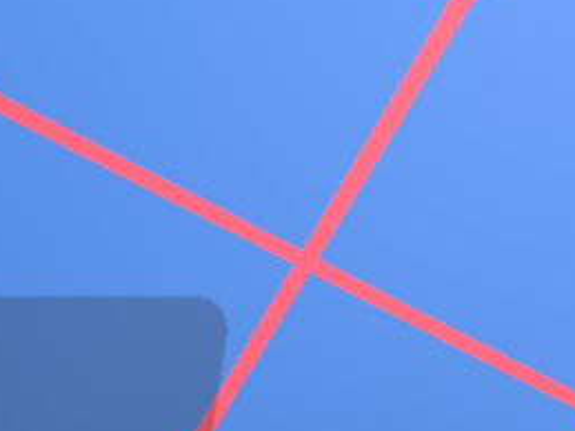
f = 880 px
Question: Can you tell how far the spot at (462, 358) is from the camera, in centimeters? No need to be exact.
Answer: Its depth is about 11 centimetres.

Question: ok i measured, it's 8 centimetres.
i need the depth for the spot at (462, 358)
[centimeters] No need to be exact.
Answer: From what you told me, 8 centimetres.

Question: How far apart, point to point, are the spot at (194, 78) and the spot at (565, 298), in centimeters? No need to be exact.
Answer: It comes to 4 centimetres.

